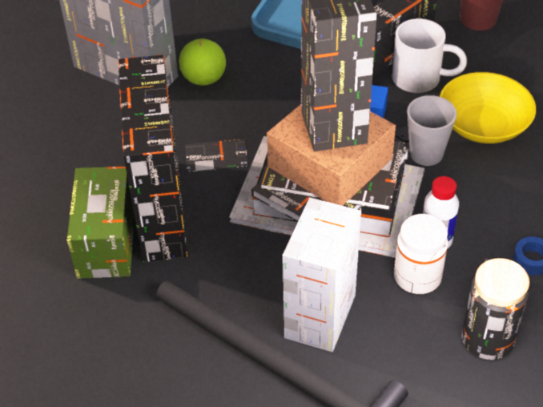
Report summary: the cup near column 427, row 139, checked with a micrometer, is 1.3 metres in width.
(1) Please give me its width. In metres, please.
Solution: 1.3 metres can't be right. It looks like about 0.06 metres.
